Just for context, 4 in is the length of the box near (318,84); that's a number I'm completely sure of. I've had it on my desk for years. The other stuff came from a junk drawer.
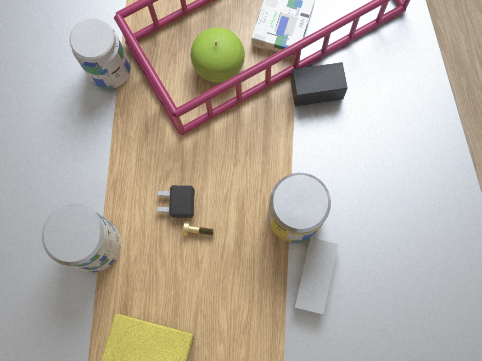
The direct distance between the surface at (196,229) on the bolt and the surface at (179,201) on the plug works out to 2 in.
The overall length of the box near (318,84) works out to 4 in.
